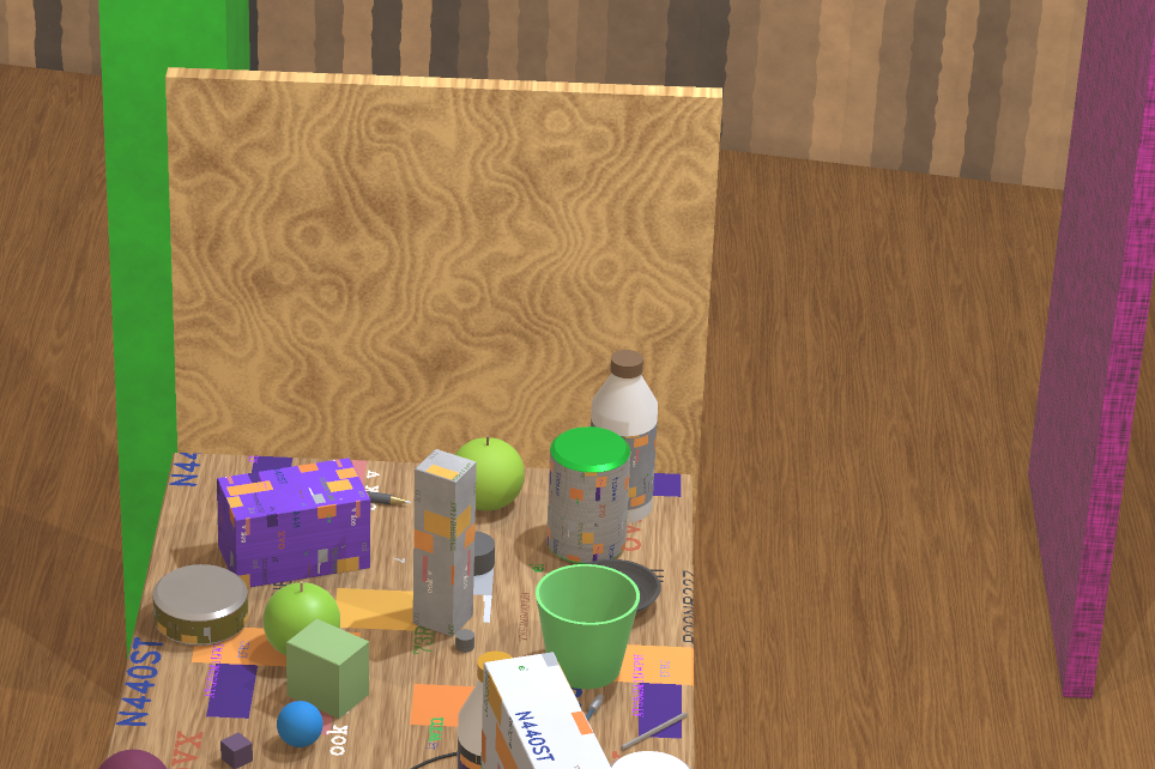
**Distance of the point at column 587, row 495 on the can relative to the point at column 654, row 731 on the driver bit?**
0.27 meters

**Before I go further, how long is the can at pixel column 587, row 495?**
0.13 meters

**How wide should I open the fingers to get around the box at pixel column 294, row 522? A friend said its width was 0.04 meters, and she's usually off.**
0.14 meters

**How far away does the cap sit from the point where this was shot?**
3.1 meters

